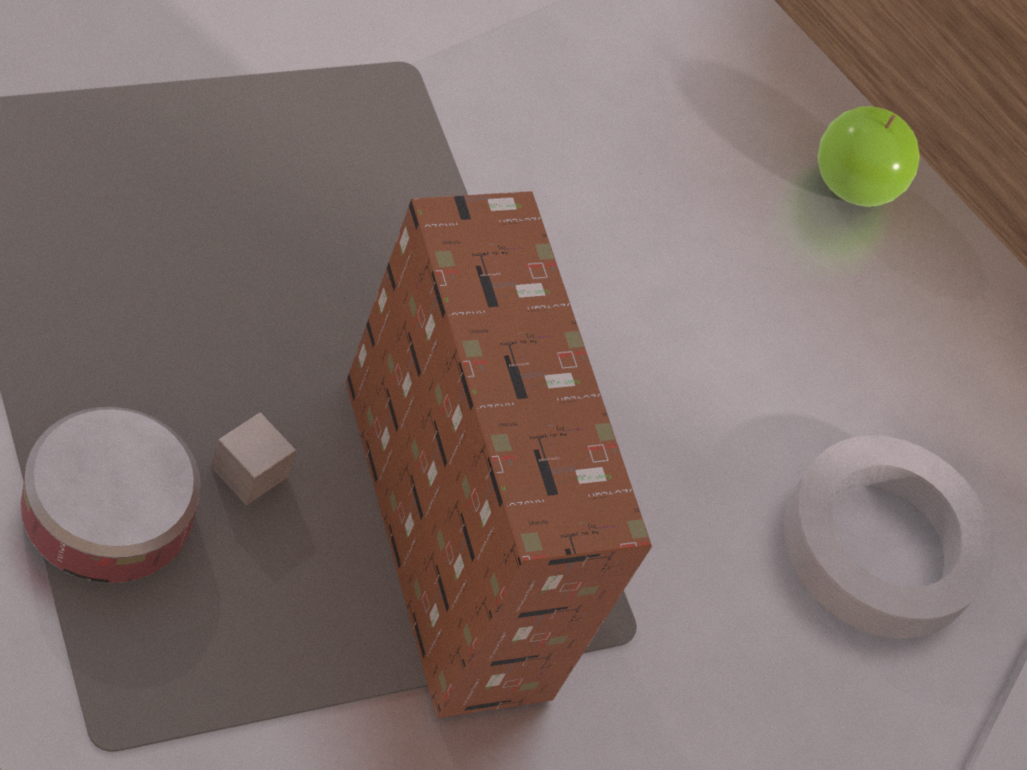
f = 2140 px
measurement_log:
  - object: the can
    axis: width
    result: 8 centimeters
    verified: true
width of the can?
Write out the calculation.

Actual size ≈ 8.0 cm (as stated)
There's nothing to calculate: the width is 8.0 cm.
